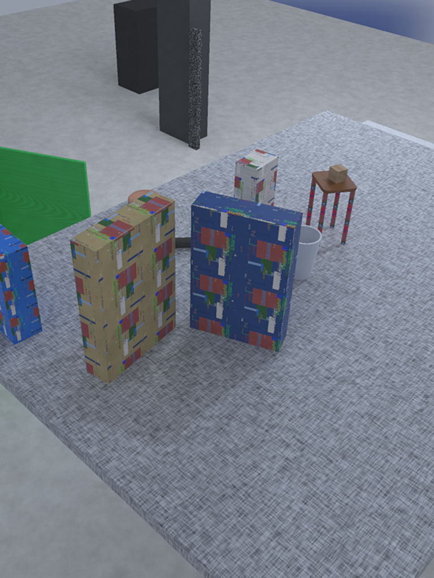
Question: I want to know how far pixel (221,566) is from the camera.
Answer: ~88.7 centimeters

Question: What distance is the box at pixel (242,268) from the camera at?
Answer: ~114.3 centimeters

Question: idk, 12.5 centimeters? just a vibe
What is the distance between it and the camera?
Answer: ~114.3 centimeters

